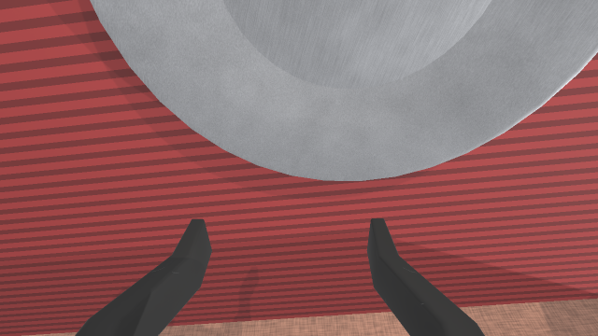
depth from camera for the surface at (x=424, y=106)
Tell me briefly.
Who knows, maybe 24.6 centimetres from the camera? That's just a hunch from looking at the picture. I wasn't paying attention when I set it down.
That's 20.1 centimetres.

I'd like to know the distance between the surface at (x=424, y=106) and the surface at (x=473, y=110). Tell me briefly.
Straight line: 2.7 centimetres.

